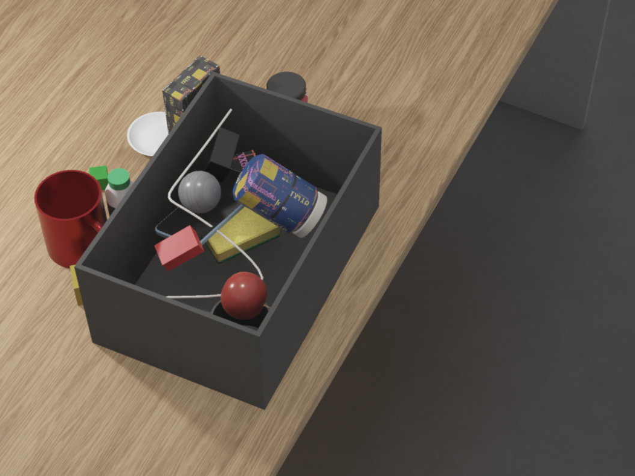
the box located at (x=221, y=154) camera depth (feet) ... 6.4
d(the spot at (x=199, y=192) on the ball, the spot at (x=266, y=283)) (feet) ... 0.6
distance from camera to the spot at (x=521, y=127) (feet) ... 10.1
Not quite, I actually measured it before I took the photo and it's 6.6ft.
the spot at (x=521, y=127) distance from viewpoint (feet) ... 6.6
